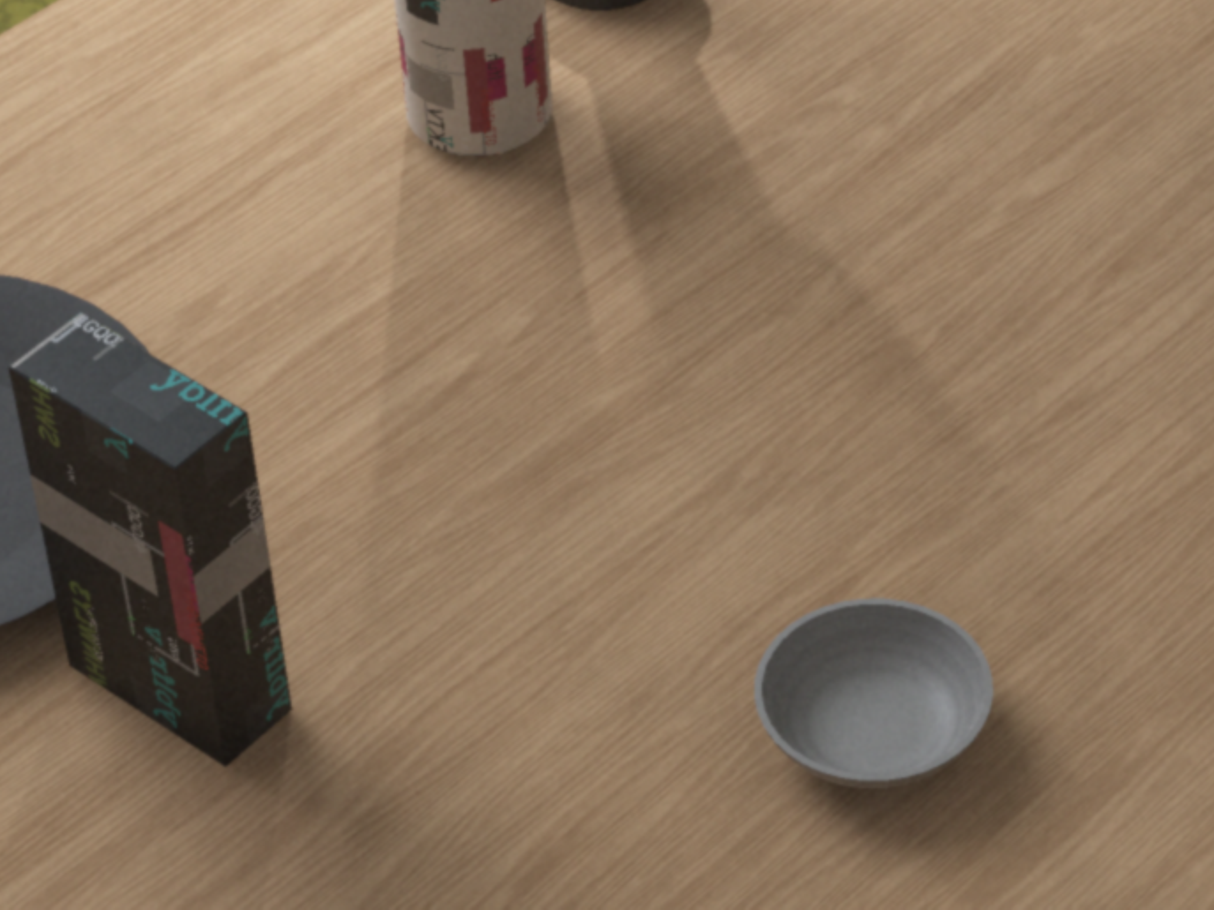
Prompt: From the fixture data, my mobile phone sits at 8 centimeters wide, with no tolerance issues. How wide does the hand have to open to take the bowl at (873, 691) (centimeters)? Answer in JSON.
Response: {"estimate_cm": 10}

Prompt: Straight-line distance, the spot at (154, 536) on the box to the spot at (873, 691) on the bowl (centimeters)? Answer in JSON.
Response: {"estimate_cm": 30}

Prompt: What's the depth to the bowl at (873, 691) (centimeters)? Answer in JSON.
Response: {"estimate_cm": 166}

